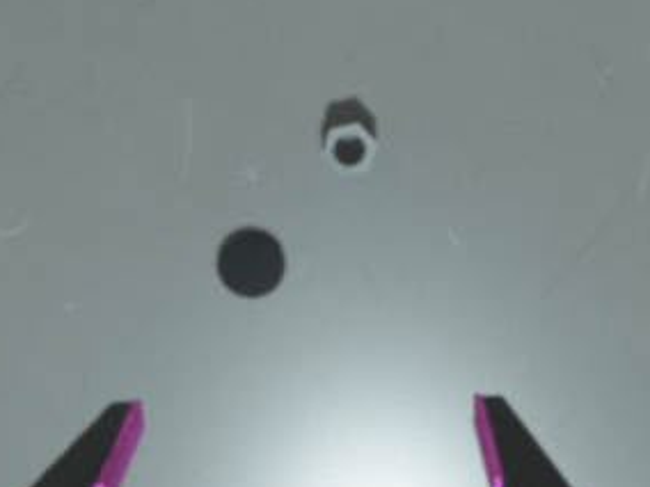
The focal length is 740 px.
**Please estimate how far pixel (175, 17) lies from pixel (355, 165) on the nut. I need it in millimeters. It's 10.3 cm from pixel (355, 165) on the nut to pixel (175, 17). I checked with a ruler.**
103 millimetres.

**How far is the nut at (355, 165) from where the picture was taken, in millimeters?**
328 millimetres.

